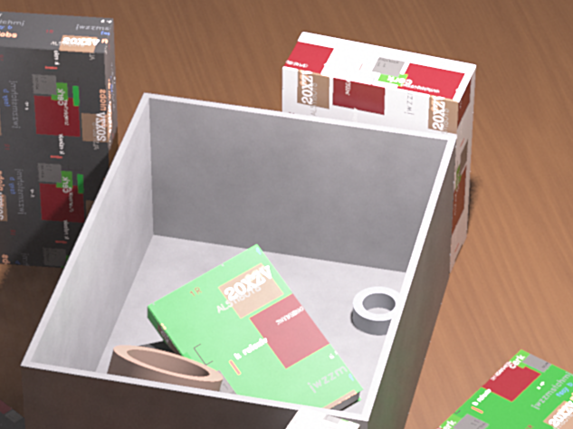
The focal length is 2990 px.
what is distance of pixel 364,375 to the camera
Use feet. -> about 9.1 feet
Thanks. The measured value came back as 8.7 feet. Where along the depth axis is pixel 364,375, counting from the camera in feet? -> 8.7 feet
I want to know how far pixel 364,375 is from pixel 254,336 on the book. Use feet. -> about 0.4 feet
